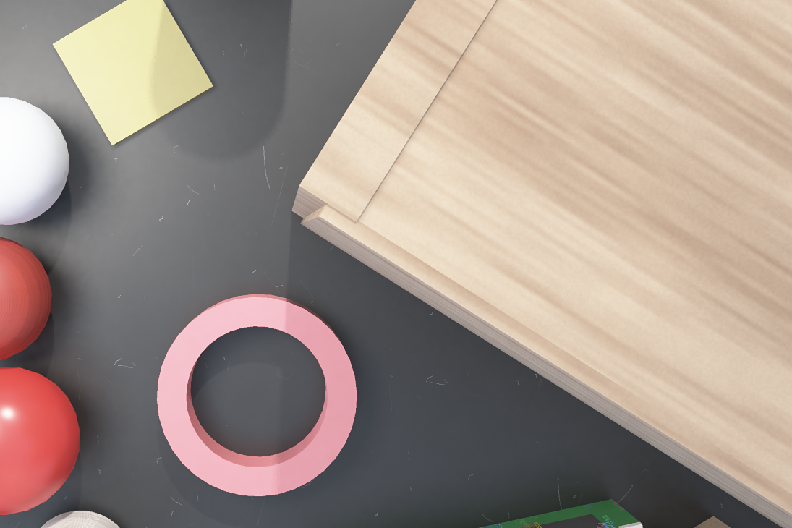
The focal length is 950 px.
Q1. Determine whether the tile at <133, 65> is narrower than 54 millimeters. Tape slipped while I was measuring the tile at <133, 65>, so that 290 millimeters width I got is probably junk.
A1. no

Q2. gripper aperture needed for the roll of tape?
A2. about 107 millimeters

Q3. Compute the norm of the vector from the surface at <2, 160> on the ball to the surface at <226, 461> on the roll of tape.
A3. about 196 millimeters

